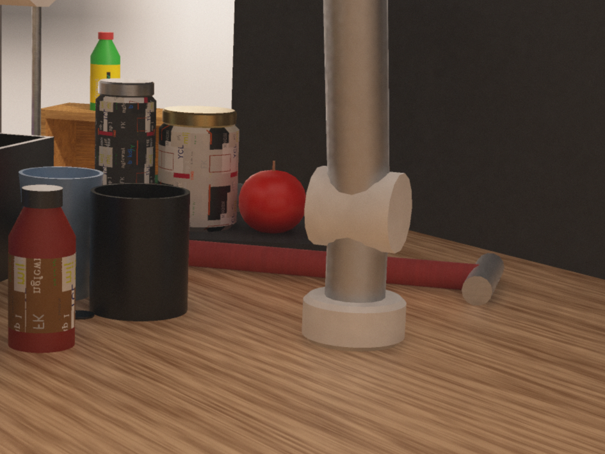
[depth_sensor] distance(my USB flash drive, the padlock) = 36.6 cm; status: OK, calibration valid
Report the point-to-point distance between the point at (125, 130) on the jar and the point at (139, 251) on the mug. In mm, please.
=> ~335 millimeters
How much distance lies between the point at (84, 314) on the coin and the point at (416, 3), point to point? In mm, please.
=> ~598 millimeters
